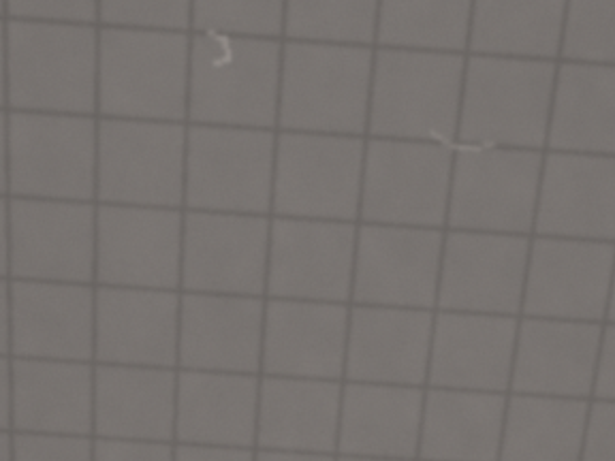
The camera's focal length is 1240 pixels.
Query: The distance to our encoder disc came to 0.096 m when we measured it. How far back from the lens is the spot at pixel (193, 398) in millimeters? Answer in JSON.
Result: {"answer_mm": 213}
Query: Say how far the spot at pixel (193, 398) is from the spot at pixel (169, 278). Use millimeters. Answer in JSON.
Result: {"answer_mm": 22}
